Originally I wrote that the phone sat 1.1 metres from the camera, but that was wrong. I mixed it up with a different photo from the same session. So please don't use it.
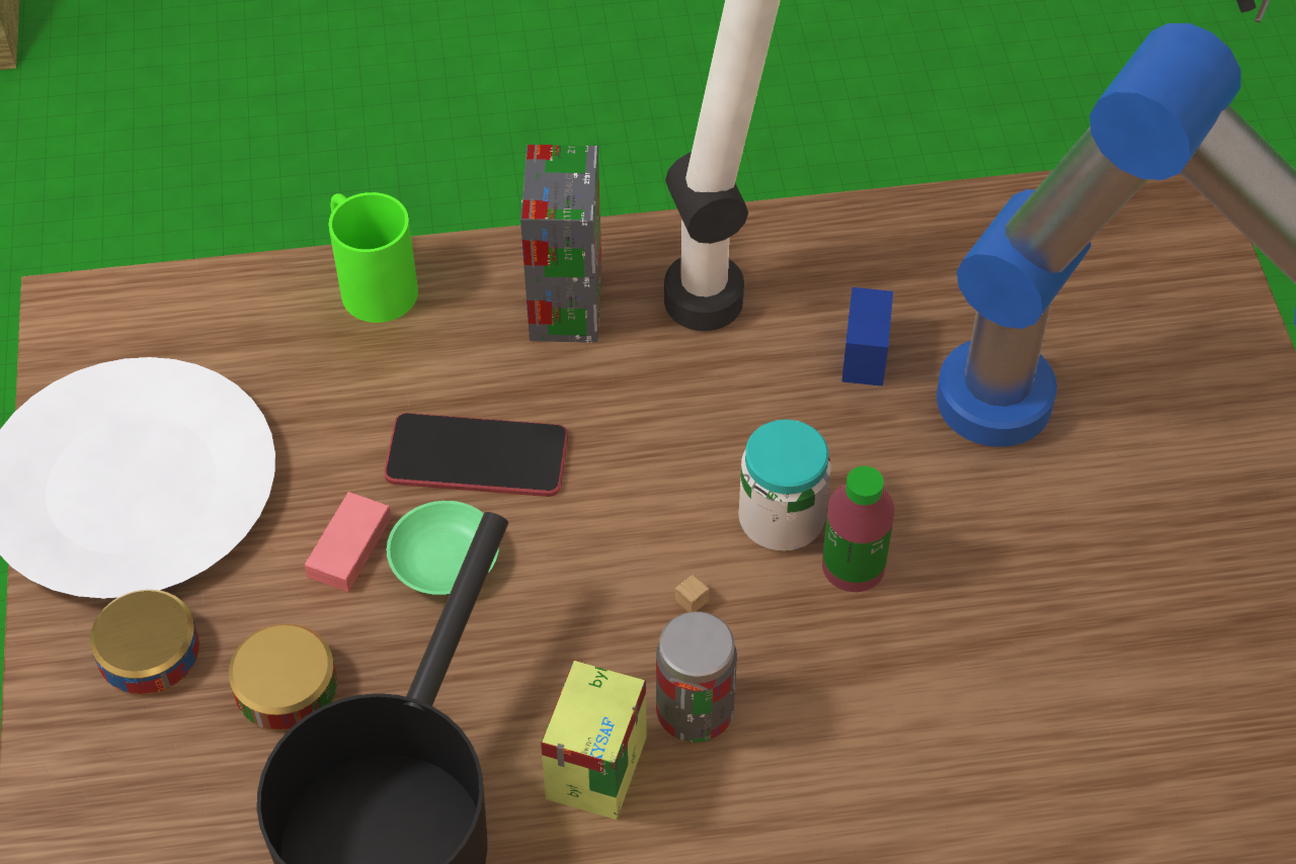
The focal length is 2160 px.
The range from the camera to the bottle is 1.8 metres.
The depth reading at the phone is 1.9 metres.
